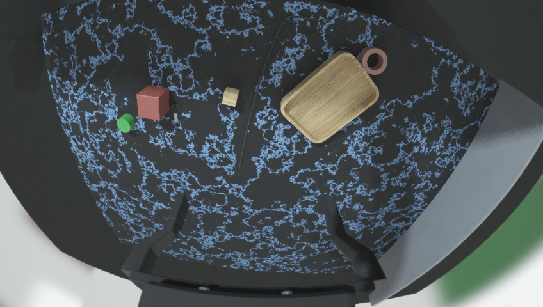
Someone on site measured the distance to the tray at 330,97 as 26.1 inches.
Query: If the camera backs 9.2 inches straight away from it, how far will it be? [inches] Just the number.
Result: 35.3
